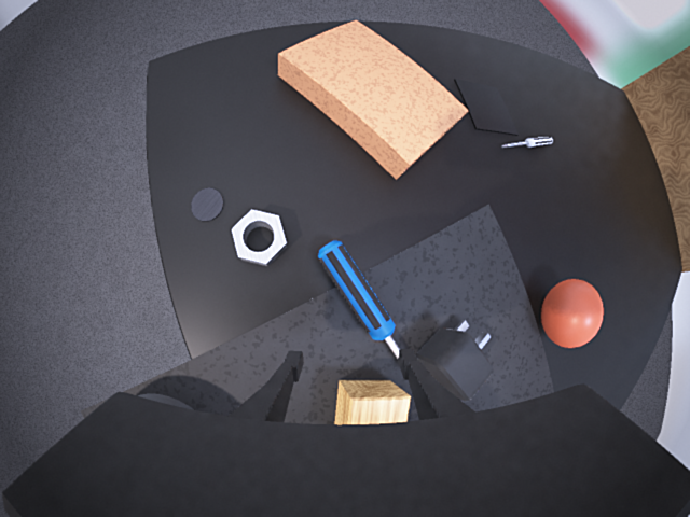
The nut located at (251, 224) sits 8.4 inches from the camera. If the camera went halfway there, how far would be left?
4.2 inches
